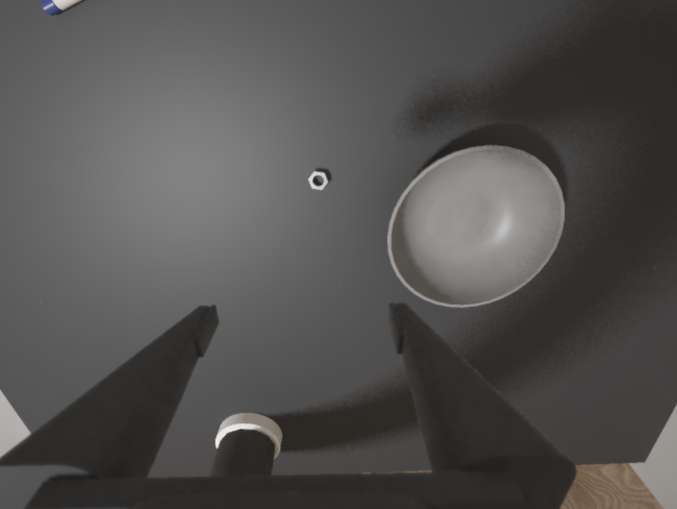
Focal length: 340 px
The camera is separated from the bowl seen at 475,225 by 345mm.
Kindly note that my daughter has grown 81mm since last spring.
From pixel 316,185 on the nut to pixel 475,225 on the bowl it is 164mm.
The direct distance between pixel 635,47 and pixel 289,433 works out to 565mm.
